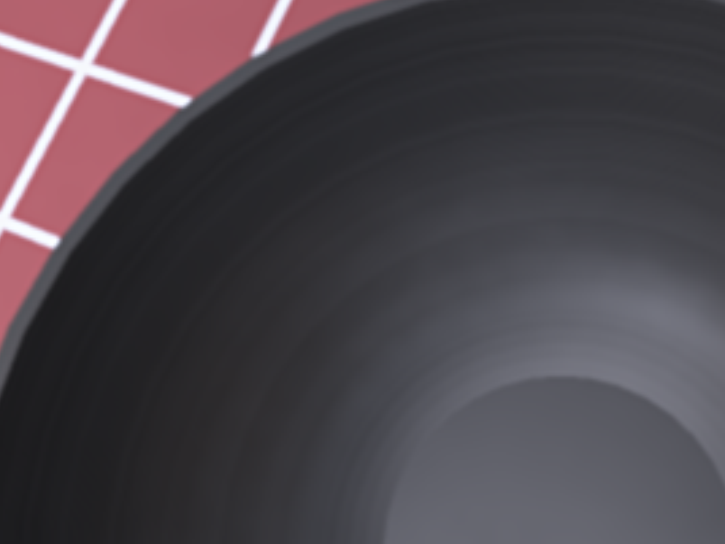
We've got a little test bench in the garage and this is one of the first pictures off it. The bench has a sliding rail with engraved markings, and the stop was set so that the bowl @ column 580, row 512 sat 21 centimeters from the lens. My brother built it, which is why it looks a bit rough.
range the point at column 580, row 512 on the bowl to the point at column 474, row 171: 7.6 centimeters
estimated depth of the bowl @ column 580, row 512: 21 centimeters
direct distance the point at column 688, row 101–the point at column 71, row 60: 18.1 centimeters
